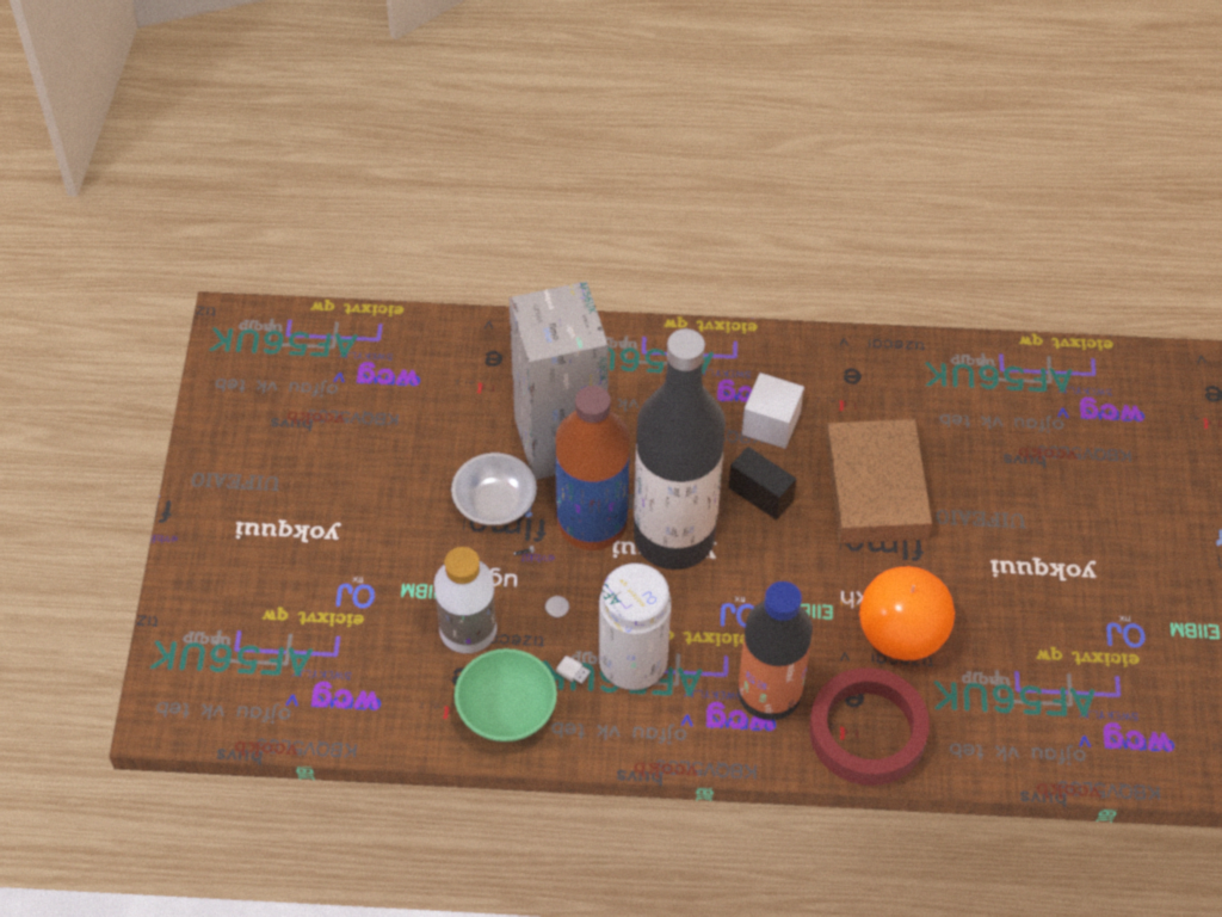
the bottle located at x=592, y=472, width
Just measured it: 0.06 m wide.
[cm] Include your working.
Physical span = 6.0 cm (given)
Answer: 6.0 cm
